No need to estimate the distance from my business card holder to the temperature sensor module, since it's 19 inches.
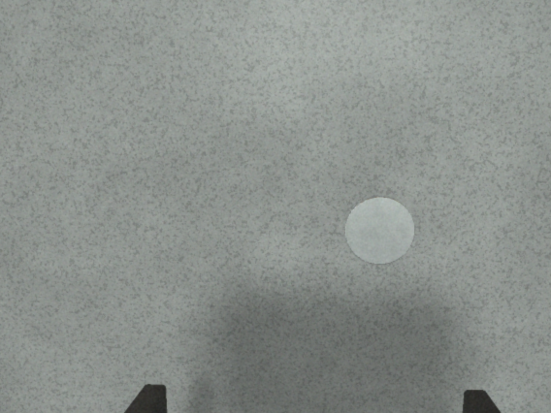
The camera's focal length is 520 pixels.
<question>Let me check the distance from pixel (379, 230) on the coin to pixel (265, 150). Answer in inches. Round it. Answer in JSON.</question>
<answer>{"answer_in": 2}</answer>
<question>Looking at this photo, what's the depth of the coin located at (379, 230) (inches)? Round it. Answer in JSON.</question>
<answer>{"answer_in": 7}</answer>
